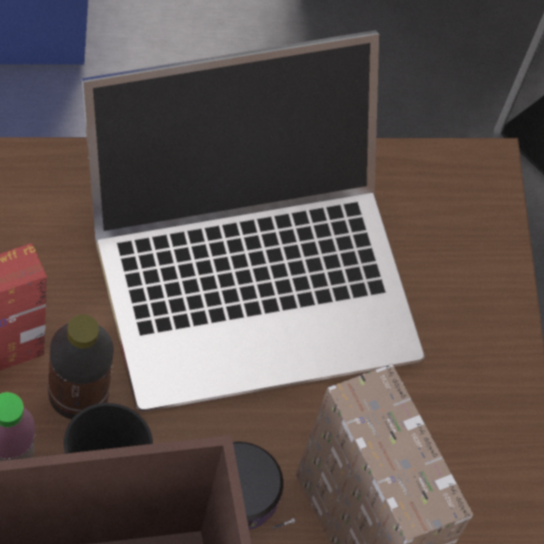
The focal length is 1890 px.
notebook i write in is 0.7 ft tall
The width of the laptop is 1 ft.
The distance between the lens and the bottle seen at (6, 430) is 5.8 ft.
